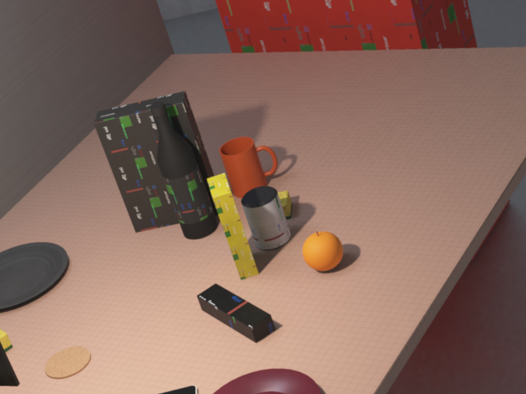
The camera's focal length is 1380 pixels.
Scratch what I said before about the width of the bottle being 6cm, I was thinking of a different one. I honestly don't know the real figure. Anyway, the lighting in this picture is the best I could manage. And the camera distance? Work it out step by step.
Real span ≈ 7.5 cm
Edges: (162, 176), (197, 164)
Apparent span = √((197 - 162)² + (176 - 164)²) = 37 px
Depth = focal length × real span / apparent span = 1380 × 7.5 / 37 = 279.7 cm
